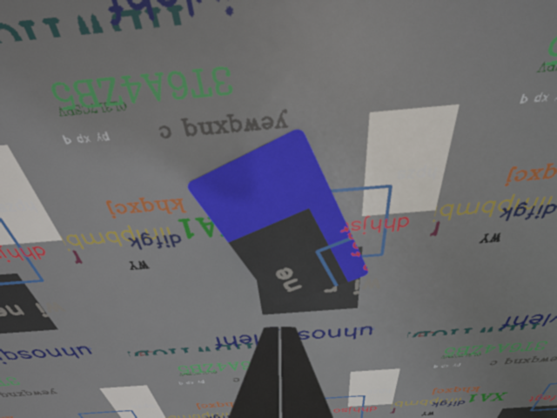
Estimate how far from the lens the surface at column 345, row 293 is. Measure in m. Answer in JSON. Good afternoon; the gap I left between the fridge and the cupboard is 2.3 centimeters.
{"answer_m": 0.166}
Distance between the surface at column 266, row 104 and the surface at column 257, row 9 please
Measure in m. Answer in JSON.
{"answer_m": 0.029}
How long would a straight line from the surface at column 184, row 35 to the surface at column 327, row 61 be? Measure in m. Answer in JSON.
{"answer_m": 0.048}
